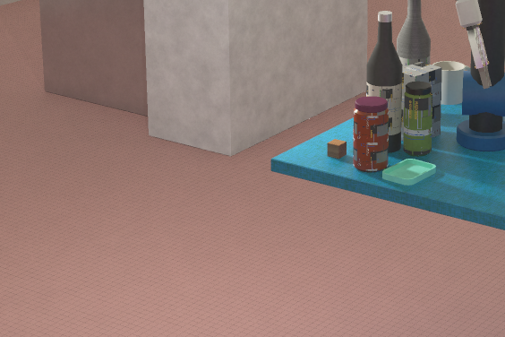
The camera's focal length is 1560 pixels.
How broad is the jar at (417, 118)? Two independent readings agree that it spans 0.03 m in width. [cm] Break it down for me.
Physical size = 3.0 cm (from the question)
There's nothing to calculate: the width is 3.0 cm.
